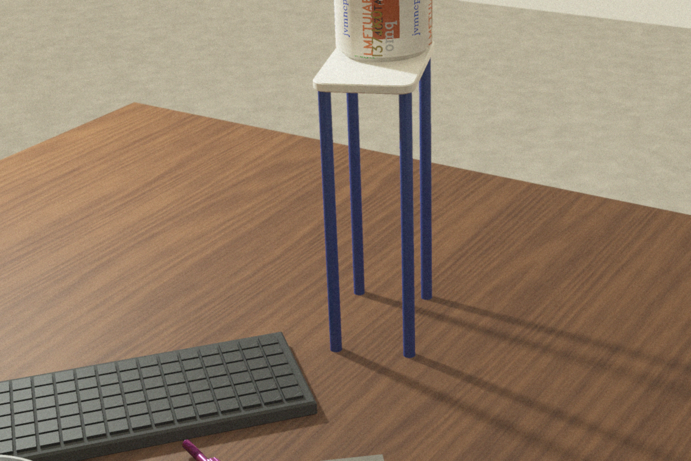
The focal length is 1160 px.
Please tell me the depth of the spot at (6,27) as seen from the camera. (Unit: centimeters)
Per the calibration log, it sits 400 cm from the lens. 400
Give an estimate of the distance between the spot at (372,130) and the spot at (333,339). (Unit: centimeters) 216.4
